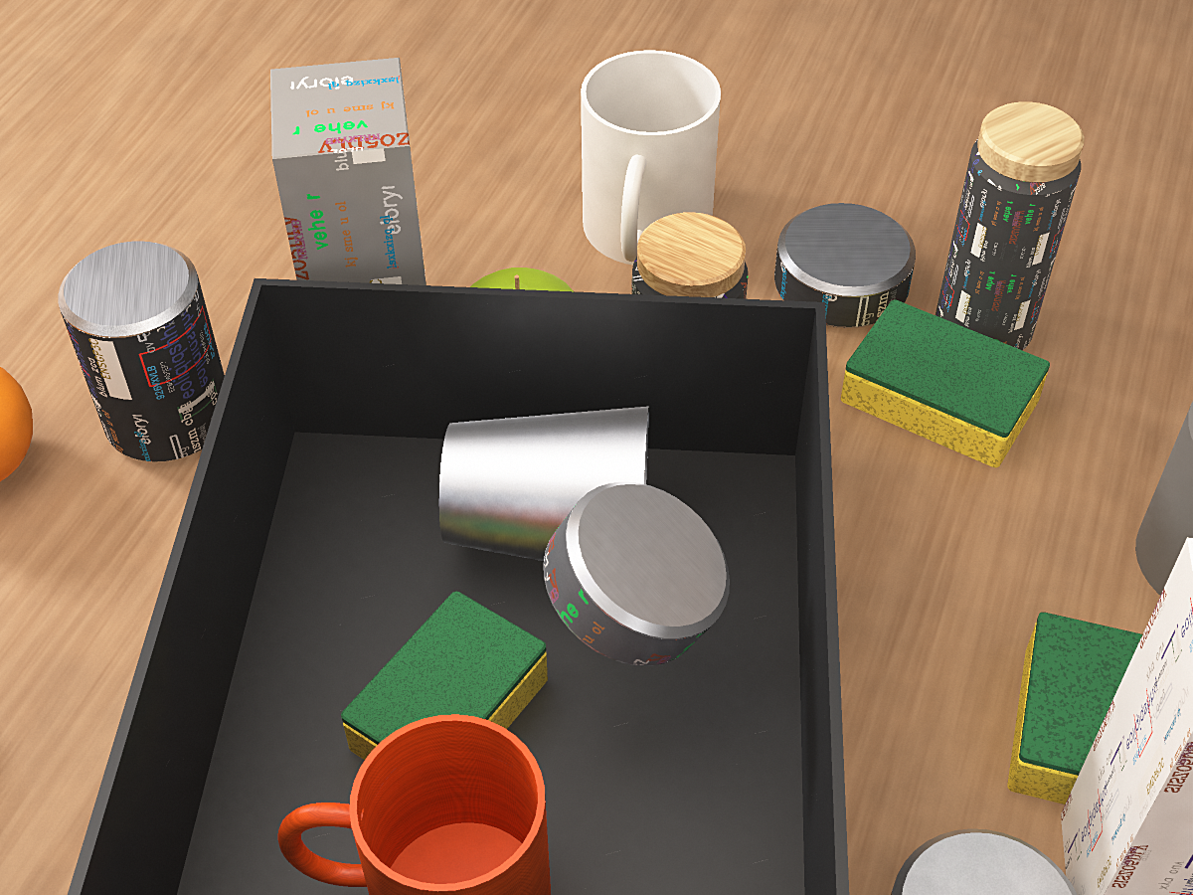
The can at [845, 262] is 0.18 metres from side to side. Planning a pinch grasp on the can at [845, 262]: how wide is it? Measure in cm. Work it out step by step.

Real span ~ 18.0 cm (your figure)
So the width is 18.0 cm.
